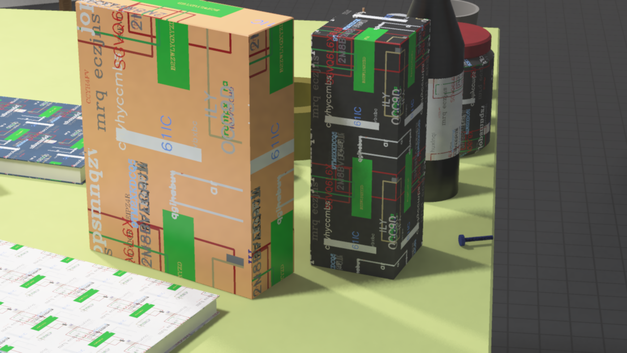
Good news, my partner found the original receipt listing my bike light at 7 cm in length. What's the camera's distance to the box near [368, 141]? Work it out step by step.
Actual span ≈ 20.6 cm
Endpoints: (362, 273), (371, 12)
Span in the image = √((371 - 362)² + (273 - 12)²) = 261 px
Focal length ≈ 1460 px
Distance from the camera = focal length · actual span / span in the image = 1460 · 20.6 / 261 = 115.2 cm
